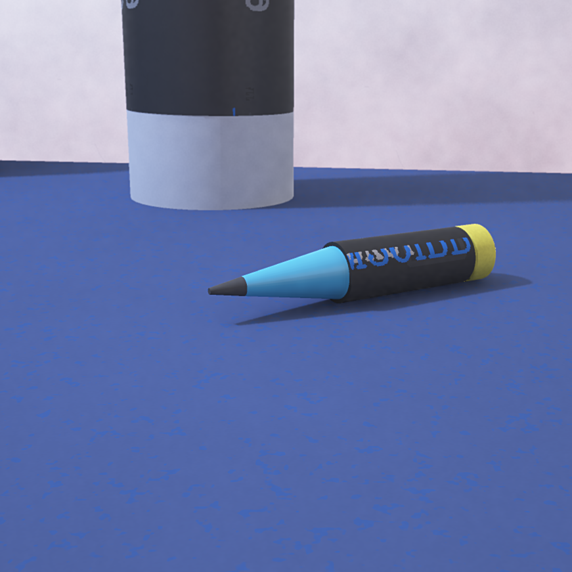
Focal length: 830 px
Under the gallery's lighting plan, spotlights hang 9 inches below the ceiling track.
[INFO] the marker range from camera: 9 inches
